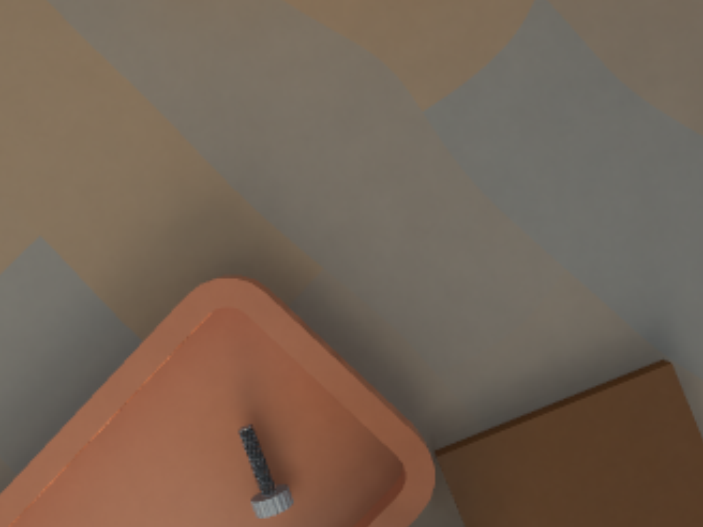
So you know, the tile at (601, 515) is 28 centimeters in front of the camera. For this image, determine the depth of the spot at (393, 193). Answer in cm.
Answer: 28 centimeters
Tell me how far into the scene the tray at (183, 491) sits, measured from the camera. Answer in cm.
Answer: 28 centimeters
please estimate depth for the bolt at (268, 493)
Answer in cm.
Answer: 27 centimeters
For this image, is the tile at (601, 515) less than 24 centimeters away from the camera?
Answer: no
